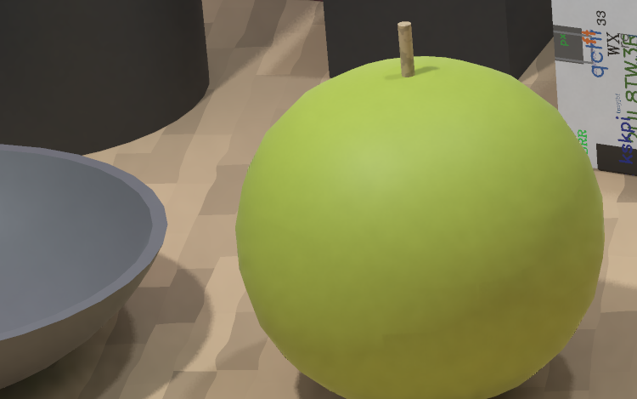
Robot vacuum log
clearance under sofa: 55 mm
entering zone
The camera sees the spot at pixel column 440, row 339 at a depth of 697 mm.
